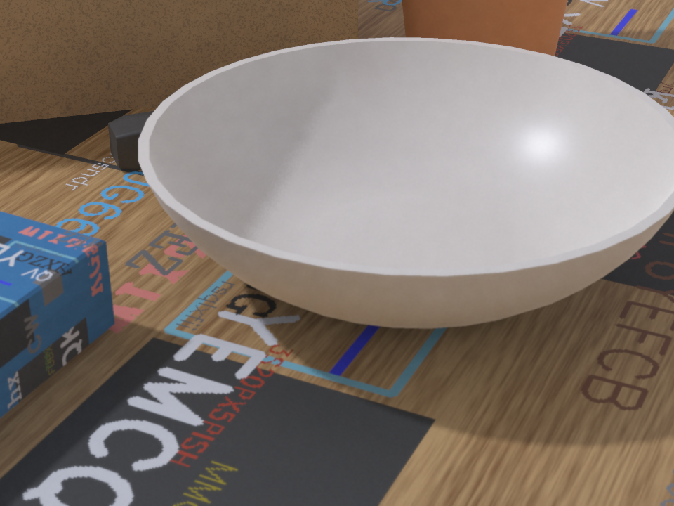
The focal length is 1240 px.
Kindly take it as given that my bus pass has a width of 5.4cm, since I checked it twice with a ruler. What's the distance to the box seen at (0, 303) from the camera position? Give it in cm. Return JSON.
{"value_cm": 29.5}
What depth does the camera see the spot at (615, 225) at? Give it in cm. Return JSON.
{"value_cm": 35.1}
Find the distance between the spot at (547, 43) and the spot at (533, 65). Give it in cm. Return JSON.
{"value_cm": 8}
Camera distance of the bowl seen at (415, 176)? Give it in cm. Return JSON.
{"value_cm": 40.2}
